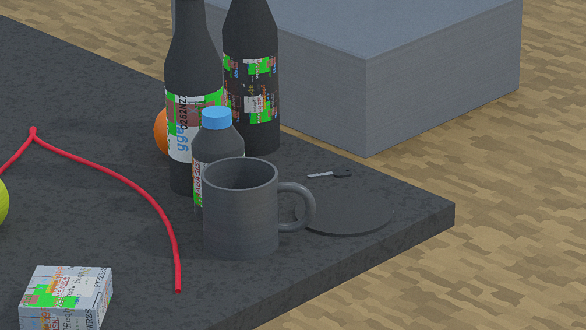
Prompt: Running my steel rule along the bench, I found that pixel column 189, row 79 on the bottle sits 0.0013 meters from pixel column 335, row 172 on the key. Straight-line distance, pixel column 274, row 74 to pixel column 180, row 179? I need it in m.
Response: 0.16 meters

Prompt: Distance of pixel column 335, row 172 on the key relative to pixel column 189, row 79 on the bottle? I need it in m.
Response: I think there's been a mix-up: it looks like 0.2 meters, not 0.0013 meters.

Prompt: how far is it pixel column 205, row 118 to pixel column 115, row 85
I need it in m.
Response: 0.38 meters

